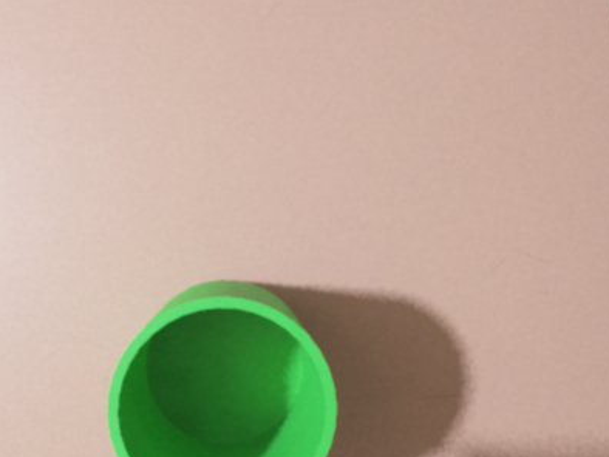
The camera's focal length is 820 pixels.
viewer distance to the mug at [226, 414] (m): 0.309
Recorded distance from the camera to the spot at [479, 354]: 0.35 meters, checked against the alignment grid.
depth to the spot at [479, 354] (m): 0.35
